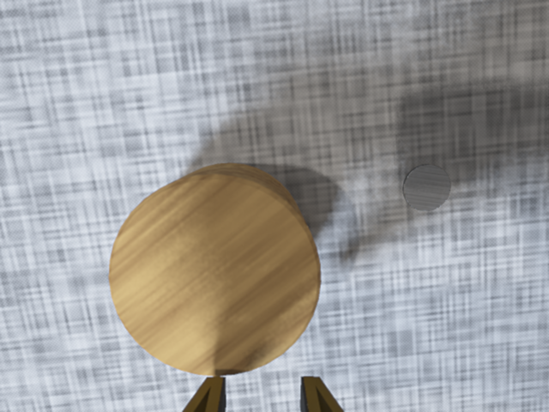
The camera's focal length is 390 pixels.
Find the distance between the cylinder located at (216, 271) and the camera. Approx. 106 millimetres.
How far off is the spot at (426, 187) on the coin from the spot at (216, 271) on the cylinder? Approx. 92 millimetres.
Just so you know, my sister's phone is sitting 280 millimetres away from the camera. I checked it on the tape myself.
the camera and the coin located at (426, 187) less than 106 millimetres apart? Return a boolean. False
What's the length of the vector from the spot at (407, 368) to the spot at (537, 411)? Approx. 64 millimetres.
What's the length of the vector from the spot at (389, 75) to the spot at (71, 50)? Approx. 118 millimetres.
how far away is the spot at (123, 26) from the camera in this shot Approx. 141 millimetres.
